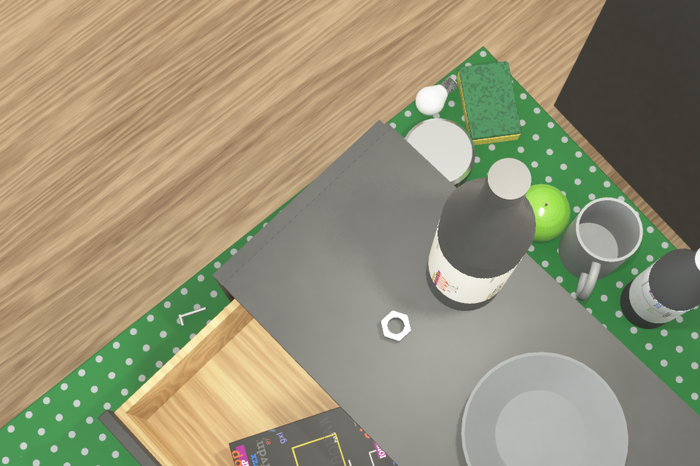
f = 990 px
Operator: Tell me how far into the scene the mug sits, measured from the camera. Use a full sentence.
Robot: The camera is separated from the mug by 45 inches.
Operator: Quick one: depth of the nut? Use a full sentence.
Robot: The nut has a depth from the camera of 37 inches.
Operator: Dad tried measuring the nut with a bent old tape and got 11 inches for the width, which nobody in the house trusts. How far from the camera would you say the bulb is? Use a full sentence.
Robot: Along the camera's viewing axis, the bulb is 45 inches out.
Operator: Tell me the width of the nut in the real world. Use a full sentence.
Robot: The span of the nut from edge to edge is 1 inch.
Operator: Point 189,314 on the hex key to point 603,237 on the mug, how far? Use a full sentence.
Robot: The direct distance between point 189,314 on the hex key and point 603,237 on the mug works out to 19 inches.
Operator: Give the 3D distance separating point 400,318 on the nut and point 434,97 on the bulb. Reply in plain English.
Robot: Straight-line distance, point 400,318 on the nut to point 434,97 on the bulb: 13 inches.
